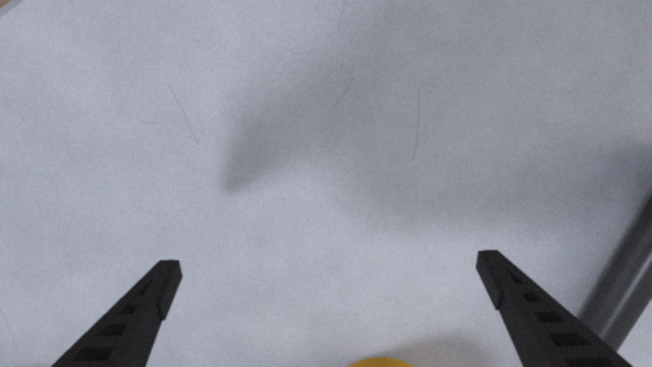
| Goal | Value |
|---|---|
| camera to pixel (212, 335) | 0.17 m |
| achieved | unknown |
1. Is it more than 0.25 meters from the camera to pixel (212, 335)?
nope
